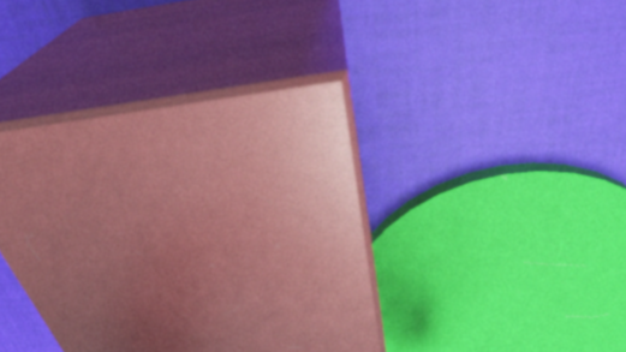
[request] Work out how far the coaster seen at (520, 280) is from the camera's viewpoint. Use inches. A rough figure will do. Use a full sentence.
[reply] The camera is separated from the coaster seen at (520, 280) by 5 inches.
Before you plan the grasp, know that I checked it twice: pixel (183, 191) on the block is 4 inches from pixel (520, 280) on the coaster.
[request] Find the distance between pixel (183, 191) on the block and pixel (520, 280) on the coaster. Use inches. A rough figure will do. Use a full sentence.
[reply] The 3D distance between pixel (183, 191) on the block and pixel (520, 280) on the coaster comes to 4 inches.
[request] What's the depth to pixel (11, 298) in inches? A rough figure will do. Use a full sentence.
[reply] Along the camera's viewing axis, pixel (11, 298) is 6 inches out.
